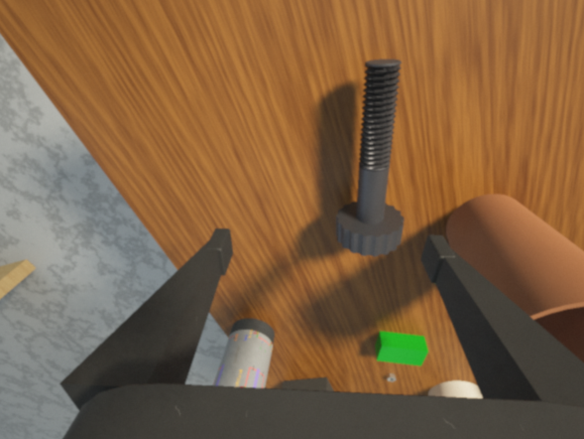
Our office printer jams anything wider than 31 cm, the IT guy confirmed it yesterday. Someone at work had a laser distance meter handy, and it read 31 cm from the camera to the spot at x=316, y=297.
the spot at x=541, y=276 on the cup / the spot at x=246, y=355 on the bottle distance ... 26 cm
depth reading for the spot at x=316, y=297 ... 31 cm
